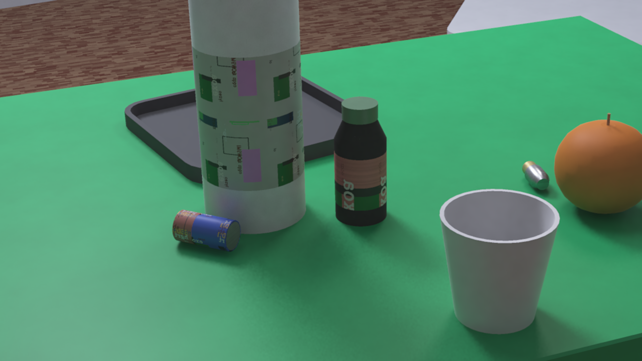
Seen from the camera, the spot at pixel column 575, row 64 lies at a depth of 50.4 inches.
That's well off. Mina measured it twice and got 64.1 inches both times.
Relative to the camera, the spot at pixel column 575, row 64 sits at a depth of 64.1 inches.
